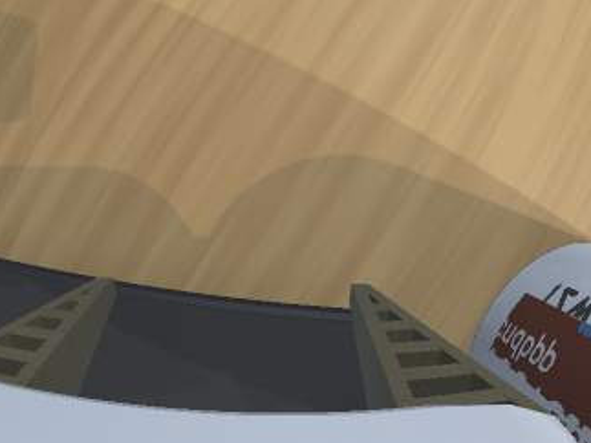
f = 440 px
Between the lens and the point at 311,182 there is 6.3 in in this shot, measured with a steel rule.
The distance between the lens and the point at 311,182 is 6.3 in.
